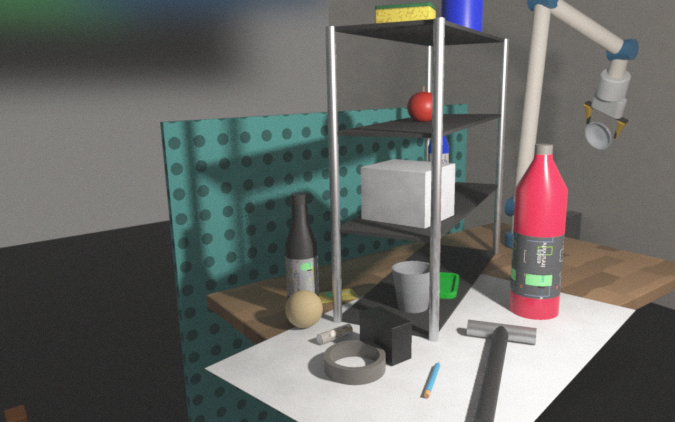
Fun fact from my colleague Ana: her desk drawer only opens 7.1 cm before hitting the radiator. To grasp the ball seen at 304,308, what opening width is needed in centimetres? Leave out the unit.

6.4

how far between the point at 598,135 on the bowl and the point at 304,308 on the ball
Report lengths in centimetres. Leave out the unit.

111.6

